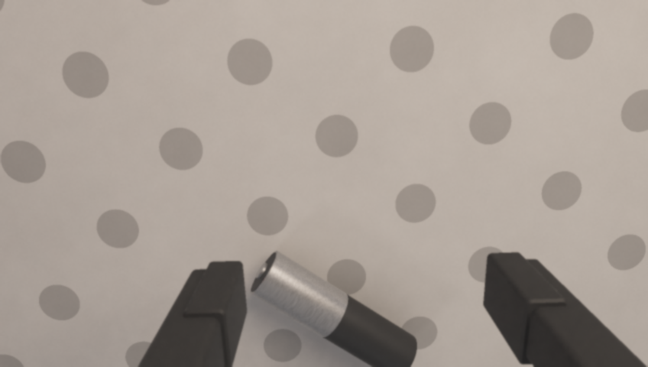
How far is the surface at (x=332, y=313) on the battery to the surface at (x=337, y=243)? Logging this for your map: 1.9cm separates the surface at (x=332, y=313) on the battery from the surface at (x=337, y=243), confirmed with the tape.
1.9cm
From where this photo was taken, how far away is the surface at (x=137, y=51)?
Approx. 10.9cm
